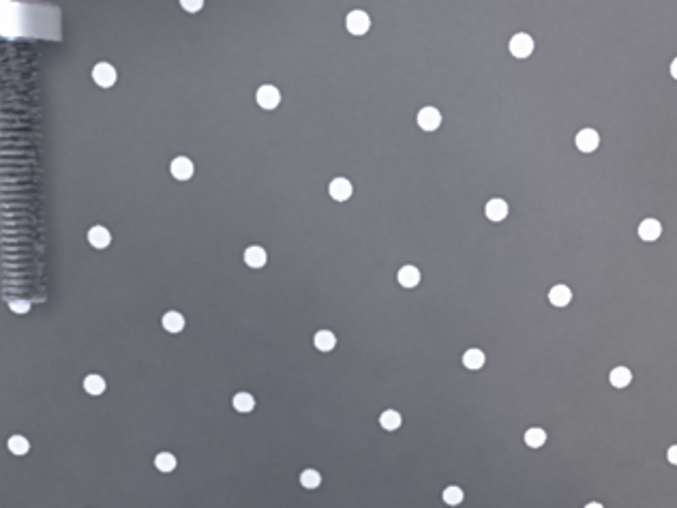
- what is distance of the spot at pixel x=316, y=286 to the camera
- 0.136 metres
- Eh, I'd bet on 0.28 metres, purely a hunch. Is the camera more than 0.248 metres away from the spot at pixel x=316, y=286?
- no
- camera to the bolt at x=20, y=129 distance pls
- 0.129 metres
